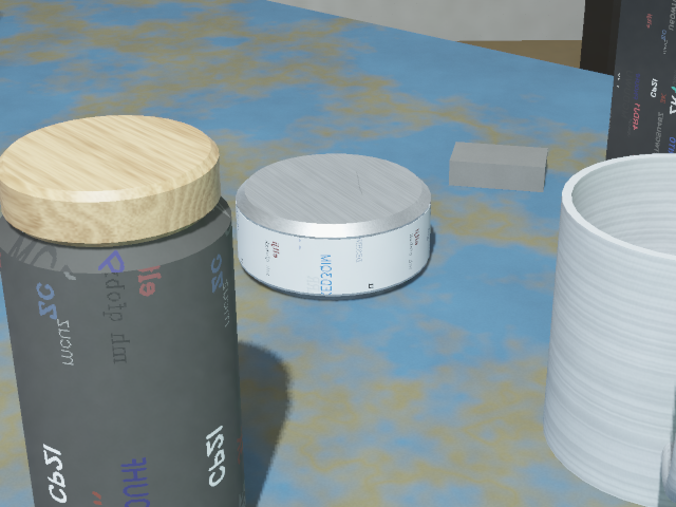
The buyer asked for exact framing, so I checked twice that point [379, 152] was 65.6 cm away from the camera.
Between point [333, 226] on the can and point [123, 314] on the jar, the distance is 19.6 cm.
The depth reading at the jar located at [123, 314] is 30.4 cm.
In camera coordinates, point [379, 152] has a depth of 65.6 cm.
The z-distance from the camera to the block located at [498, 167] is 60.6 cm.
